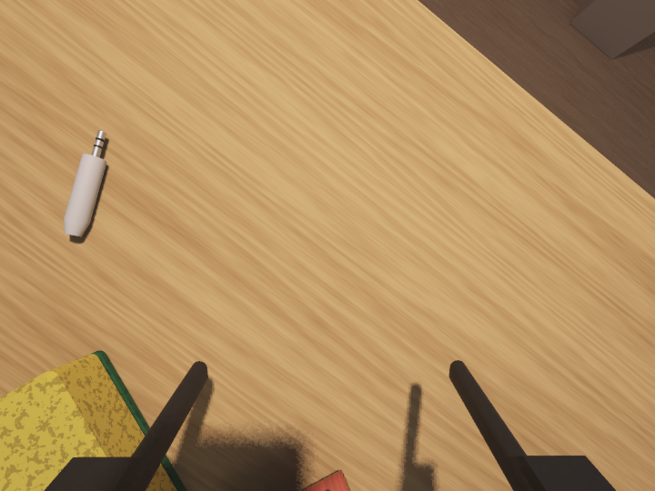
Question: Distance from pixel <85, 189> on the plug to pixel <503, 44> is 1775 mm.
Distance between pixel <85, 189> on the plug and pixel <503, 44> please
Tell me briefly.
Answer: 1775 mm

